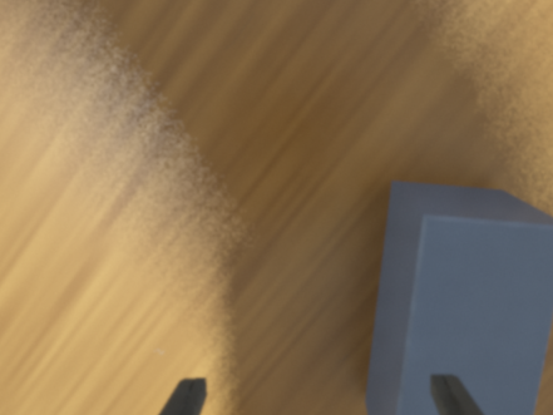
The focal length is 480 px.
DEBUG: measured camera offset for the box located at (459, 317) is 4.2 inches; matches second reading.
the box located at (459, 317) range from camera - 4.2 inches
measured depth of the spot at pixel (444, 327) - 4.2 inches
